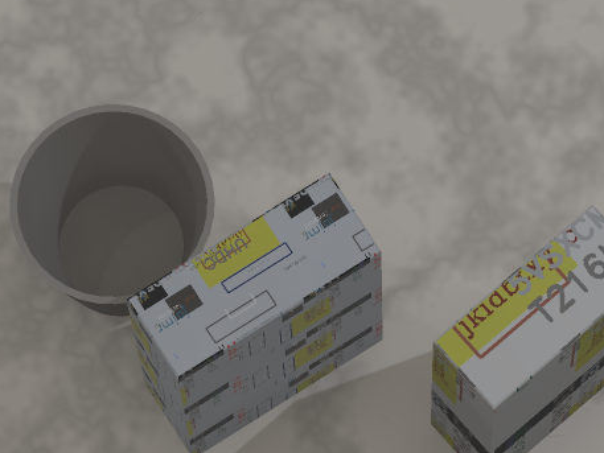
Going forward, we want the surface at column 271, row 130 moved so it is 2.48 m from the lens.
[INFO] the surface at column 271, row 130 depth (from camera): 2.49 m
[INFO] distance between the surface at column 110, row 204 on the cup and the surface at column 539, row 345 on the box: 0.26 m
